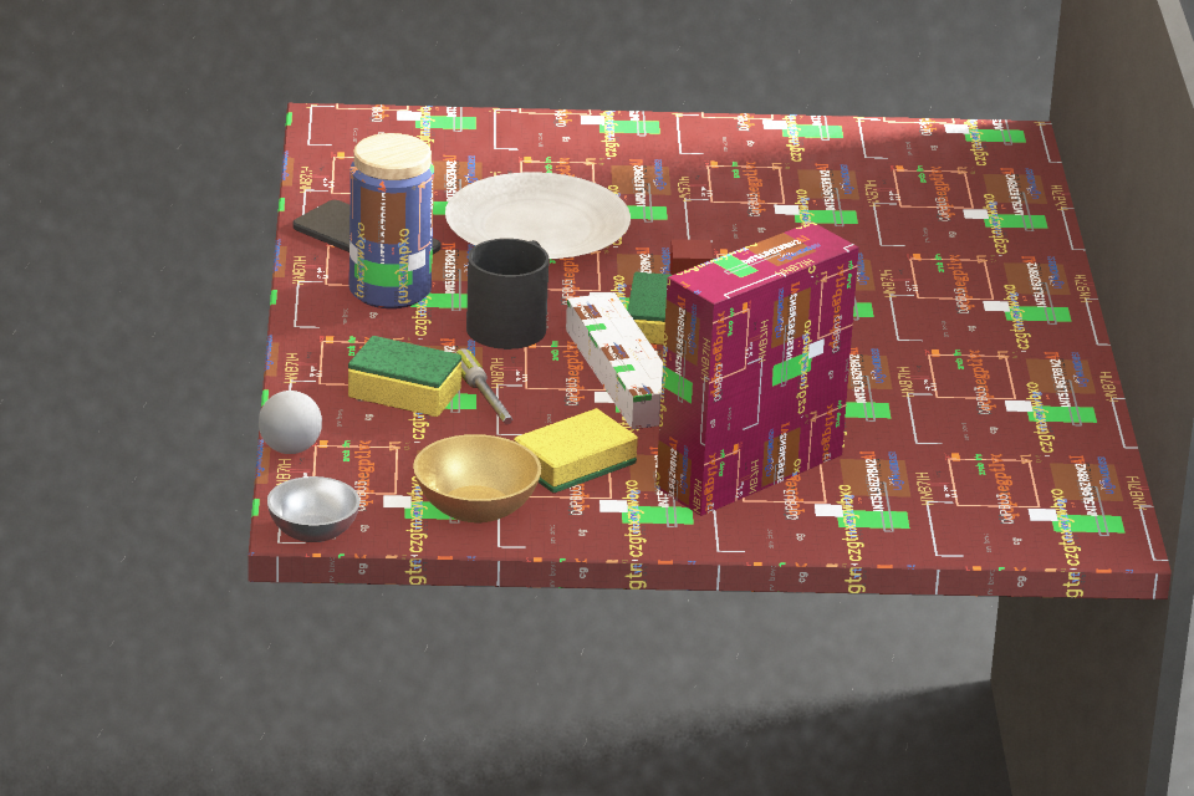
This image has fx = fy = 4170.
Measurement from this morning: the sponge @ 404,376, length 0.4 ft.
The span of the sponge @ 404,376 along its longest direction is 0.4 ft.
